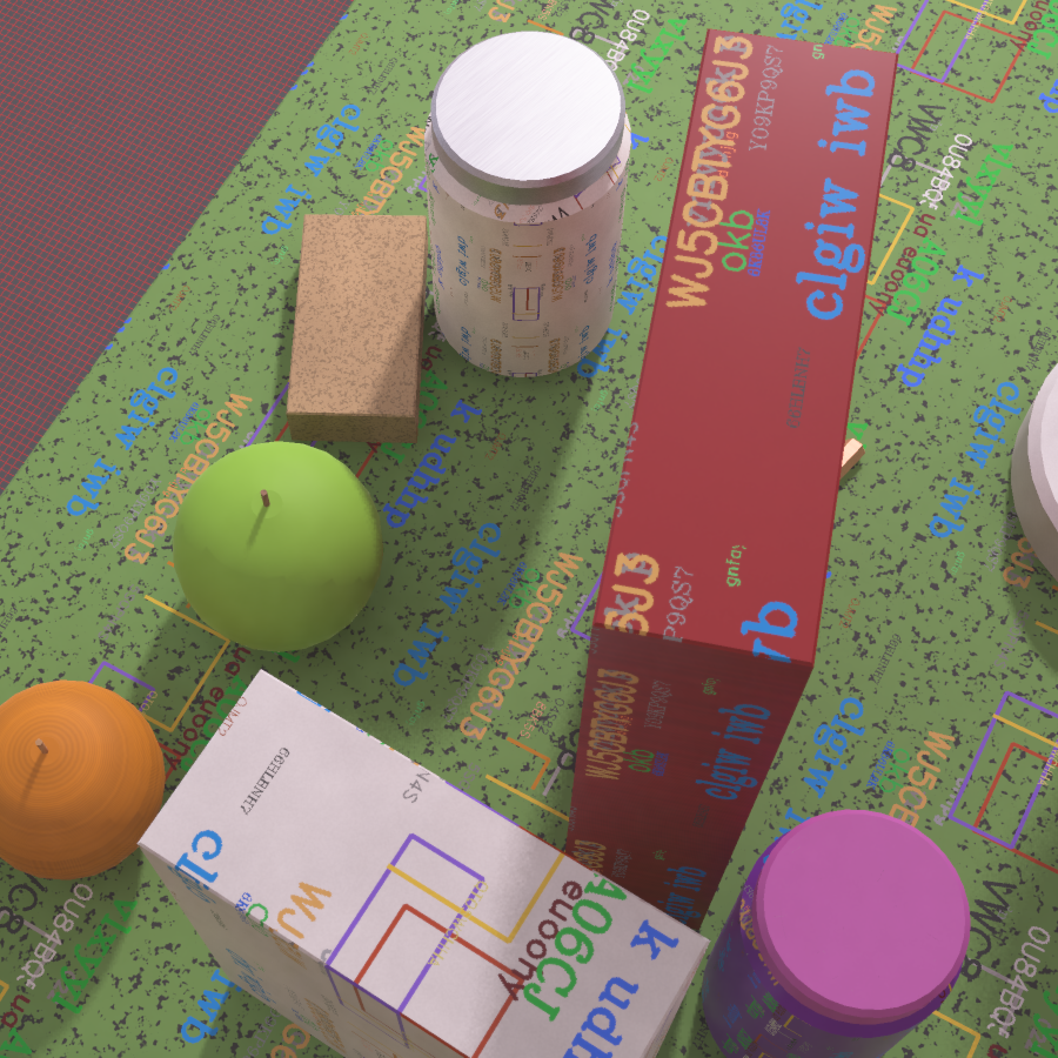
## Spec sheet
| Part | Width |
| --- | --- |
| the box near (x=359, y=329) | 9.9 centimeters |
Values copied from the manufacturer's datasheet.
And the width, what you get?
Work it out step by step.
Real span = 9.9 cm (given)
There's nothing to calculate: the width is 9.9 cm.
